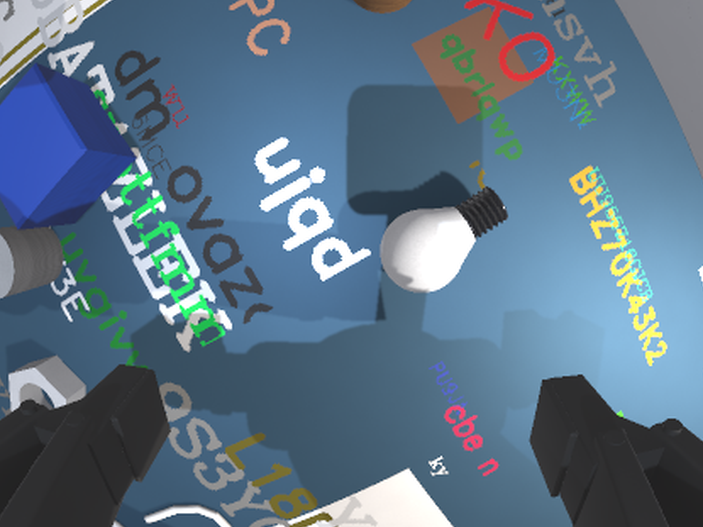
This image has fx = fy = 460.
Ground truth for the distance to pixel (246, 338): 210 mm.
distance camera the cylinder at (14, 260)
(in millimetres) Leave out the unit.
165
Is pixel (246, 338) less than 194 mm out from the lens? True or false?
false
